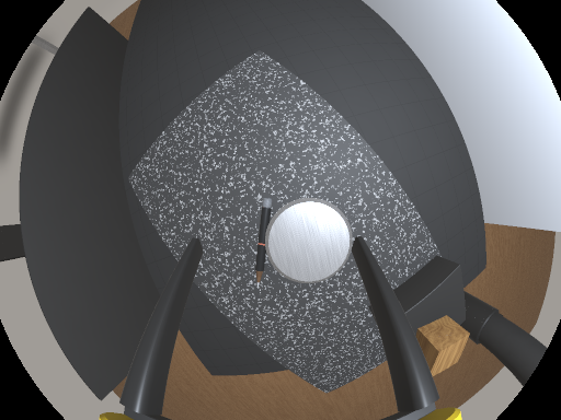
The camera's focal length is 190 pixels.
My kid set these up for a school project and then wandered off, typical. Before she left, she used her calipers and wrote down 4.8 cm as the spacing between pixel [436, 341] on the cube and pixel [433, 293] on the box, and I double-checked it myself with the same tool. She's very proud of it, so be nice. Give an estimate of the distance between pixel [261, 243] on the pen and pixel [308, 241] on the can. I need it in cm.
4.7 cm
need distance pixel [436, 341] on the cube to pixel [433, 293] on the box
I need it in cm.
4.8 cm
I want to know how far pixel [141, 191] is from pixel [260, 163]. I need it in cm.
15.6 cm
